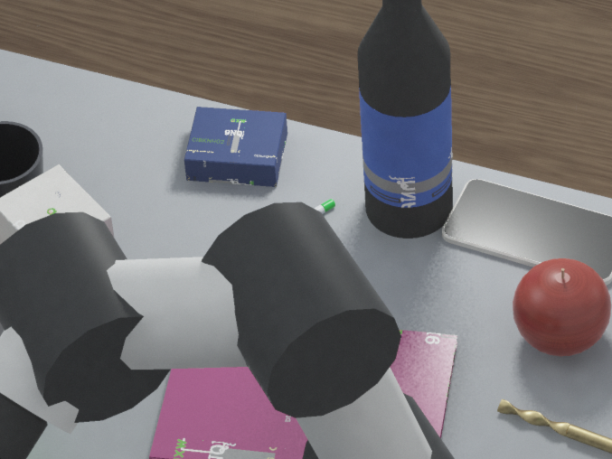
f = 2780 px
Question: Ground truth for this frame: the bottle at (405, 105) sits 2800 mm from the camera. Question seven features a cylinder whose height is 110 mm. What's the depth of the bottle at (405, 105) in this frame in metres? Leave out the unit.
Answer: 2.8

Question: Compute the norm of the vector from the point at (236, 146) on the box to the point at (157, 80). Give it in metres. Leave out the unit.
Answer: 1.49

